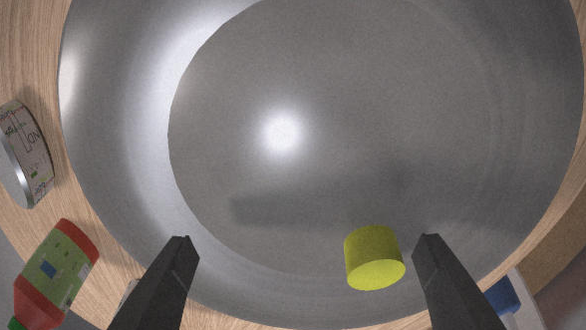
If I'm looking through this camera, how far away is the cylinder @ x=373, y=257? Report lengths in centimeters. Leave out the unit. 9.6
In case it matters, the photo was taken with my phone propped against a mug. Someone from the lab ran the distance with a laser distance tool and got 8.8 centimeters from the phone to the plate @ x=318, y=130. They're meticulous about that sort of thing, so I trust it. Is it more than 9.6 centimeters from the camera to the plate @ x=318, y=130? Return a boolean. false
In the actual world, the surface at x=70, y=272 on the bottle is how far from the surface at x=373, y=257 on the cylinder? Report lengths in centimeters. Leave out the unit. 24.1
